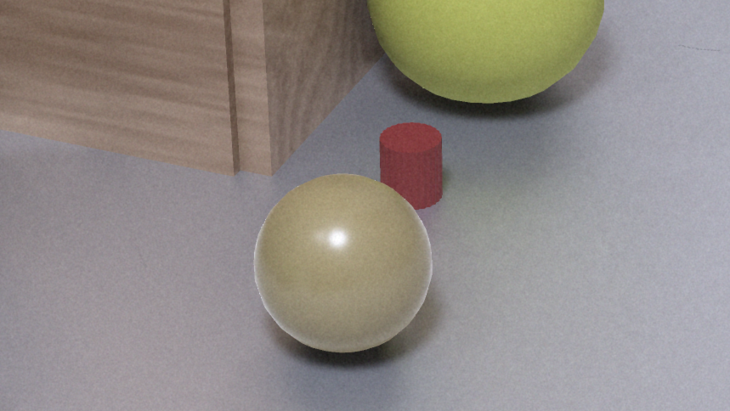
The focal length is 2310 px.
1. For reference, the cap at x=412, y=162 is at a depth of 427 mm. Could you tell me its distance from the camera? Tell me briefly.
That's 427 mm.
